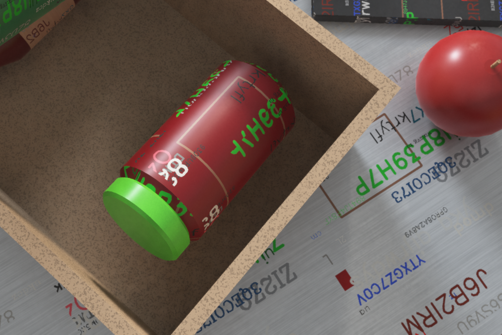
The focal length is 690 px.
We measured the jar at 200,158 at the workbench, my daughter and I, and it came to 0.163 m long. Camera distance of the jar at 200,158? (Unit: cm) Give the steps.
Physical size ≈ 16.3 cm (your figure)
Edges: (129, 235), (277, 79)
Size in pixels = √((277 - 129)² + (235 - 79)²) = 215 px
Depth = focal length × physical size / size in pixels = 690 × 16.3 / 215 = 52.3 cm
